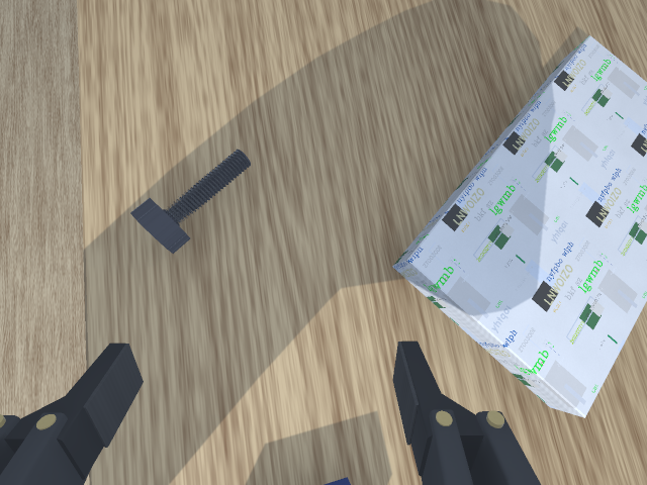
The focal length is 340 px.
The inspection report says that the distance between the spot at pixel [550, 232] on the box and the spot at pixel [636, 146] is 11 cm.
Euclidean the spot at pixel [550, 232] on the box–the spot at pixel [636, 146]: 11 cm
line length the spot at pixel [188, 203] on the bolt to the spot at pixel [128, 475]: 15.3 cm
